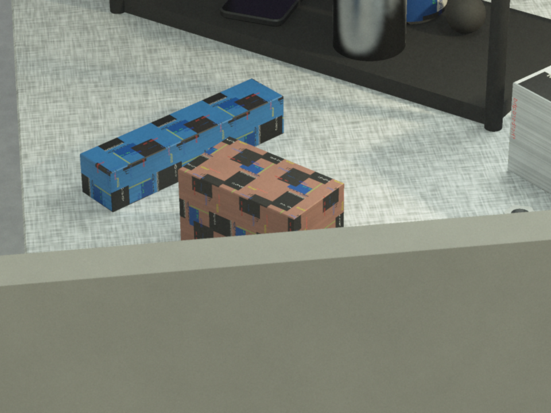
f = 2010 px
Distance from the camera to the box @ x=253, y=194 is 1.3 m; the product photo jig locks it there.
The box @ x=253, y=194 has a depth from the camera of 1.3 m.
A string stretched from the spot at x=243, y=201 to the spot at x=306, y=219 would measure 0.044 m.
